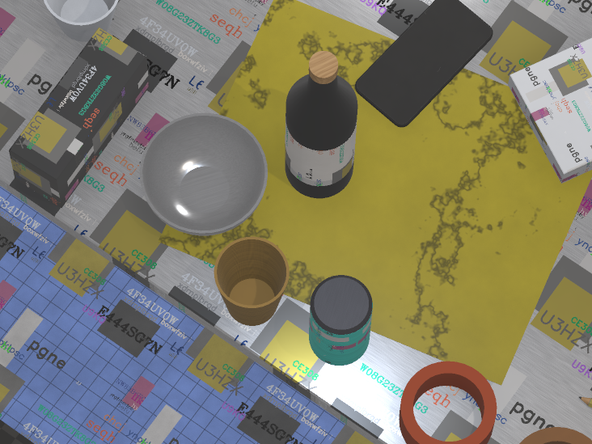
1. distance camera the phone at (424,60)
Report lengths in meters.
3.66 meters
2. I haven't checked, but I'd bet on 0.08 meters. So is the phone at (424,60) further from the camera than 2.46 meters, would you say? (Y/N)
Y
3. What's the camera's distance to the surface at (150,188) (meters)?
3.58 meters
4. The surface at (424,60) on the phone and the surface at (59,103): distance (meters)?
0.42 meters
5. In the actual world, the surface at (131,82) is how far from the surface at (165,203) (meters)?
0.14 meters
